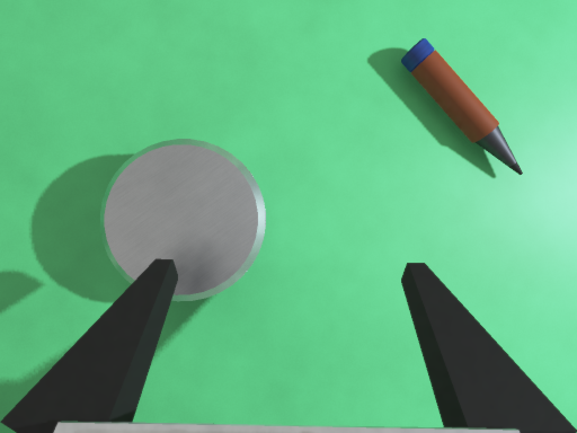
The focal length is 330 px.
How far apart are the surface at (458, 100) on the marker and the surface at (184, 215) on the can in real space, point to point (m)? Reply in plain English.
My estimate is 0.174 metres.
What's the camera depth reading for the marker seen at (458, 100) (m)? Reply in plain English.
It's about 0.202 metres away.
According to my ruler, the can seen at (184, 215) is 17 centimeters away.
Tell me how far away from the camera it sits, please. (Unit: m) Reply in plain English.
I'll go with the given 0.17 metres.
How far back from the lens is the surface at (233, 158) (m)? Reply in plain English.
The camera is 0.175 metres from the surface at (233, 158).
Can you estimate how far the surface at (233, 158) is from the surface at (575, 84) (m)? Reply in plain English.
0.236 metres
